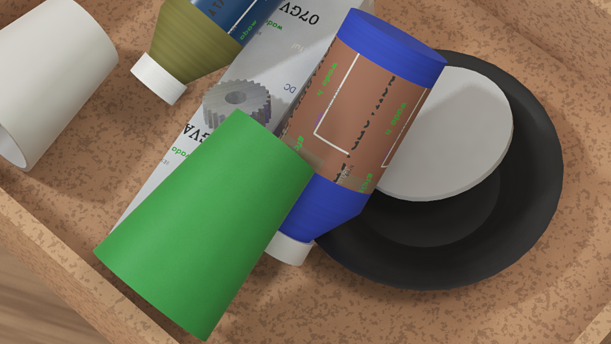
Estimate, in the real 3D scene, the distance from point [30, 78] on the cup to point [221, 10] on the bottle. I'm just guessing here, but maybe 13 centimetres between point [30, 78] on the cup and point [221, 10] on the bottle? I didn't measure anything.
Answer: ~10.8 centimetres.
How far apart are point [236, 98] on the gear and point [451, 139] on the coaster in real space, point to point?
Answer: ~11.7 centimetres.
